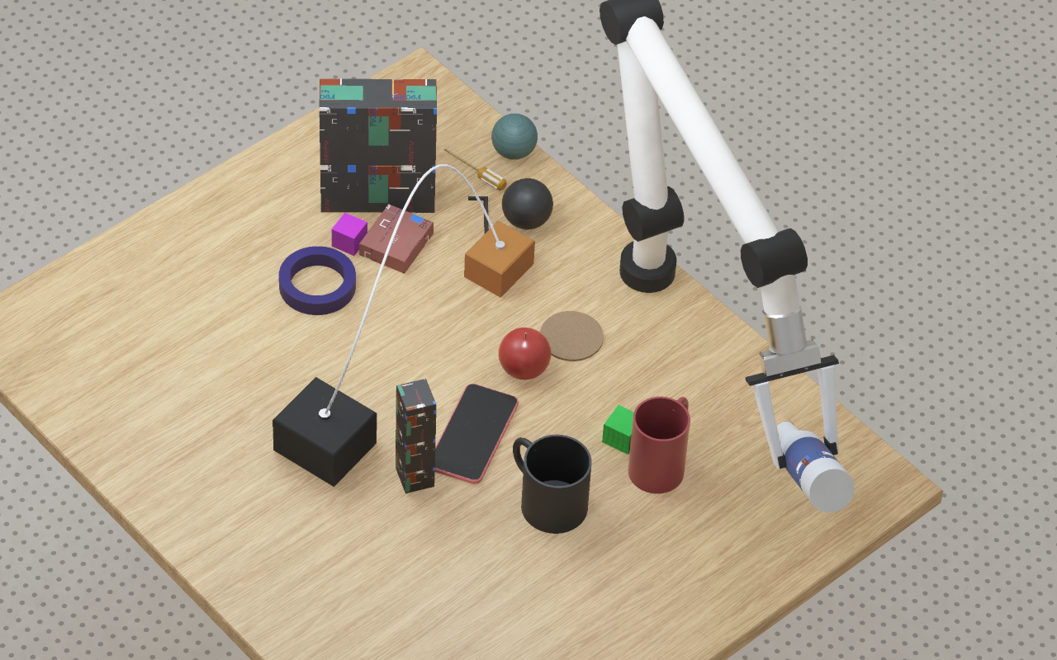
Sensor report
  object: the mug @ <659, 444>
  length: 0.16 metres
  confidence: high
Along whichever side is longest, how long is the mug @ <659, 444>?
0.16 metres, as you mentioned.
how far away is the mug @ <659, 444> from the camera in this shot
That's 5.31 metres.
